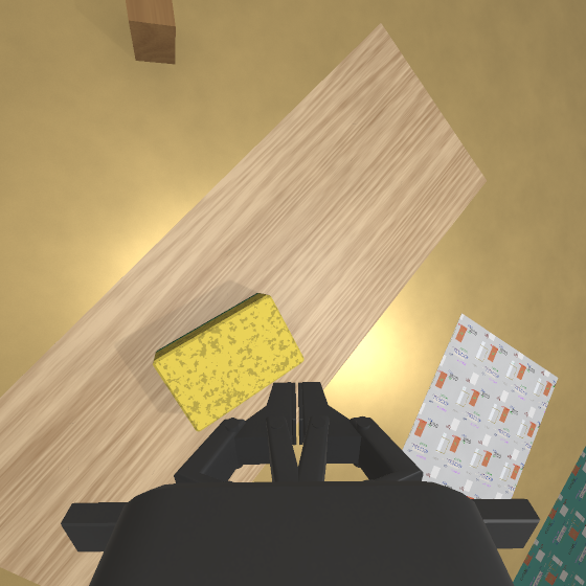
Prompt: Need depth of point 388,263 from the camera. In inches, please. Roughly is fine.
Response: 14

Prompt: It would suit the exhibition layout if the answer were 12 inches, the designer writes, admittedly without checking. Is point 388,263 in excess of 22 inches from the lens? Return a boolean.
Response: False

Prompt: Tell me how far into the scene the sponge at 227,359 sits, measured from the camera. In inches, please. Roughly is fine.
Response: 10

